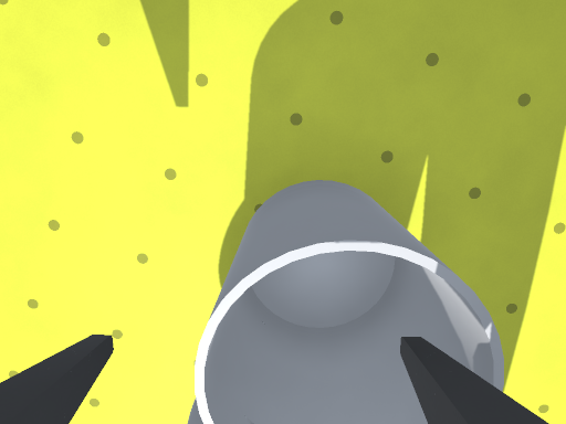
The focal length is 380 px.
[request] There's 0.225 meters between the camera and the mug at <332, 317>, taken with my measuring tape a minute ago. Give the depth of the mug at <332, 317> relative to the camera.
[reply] 0.225 meters.
